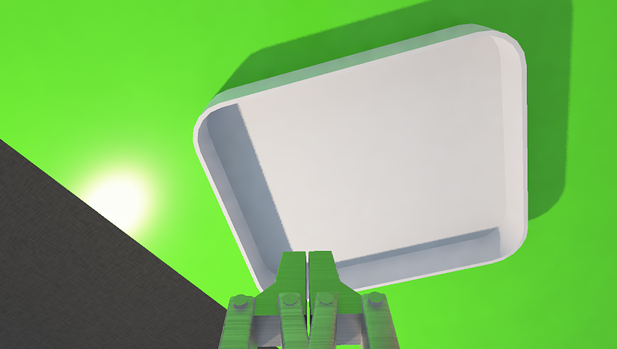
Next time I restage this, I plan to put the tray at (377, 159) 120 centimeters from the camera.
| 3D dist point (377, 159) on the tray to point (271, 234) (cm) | 14 |
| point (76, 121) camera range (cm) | 36 |
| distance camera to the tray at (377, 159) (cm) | 38 |
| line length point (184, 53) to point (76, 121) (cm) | 12 |
